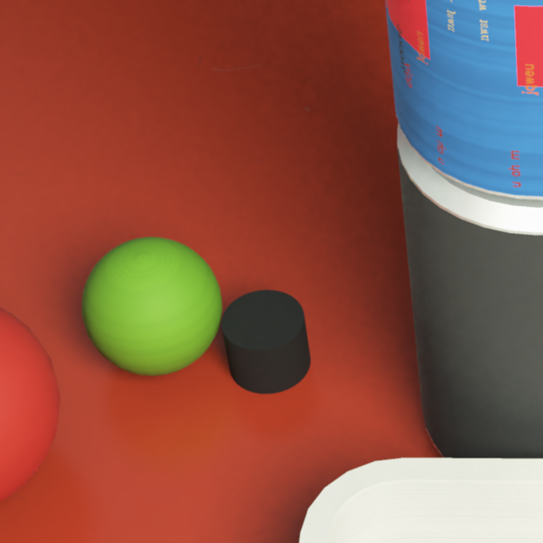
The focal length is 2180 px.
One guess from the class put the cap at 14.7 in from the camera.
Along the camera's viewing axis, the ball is 23.8 in out.
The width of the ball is 1.5 in.
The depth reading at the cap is 24.2 in.
